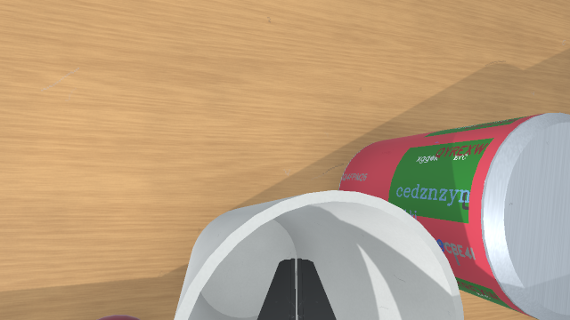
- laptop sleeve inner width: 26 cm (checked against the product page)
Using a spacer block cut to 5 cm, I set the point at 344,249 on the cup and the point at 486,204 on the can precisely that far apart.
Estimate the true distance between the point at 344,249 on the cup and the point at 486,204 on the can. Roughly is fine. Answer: 5 cm
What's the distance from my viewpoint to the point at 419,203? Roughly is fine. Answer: 12 cm
